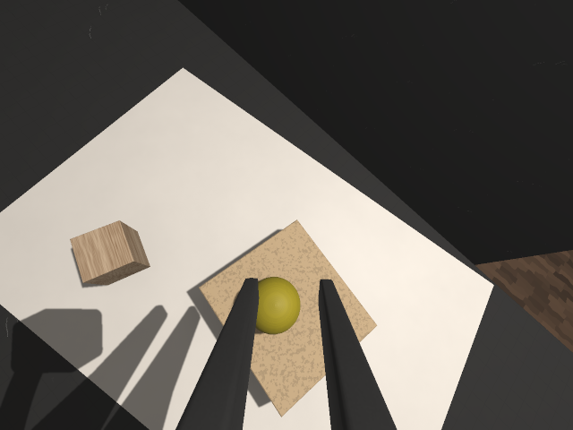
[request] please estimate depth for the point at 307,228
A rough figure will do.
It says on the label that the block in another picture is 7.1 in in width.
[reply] 11 in
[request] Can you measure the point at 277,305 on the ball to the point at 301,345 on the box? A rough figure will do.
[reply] 2 in
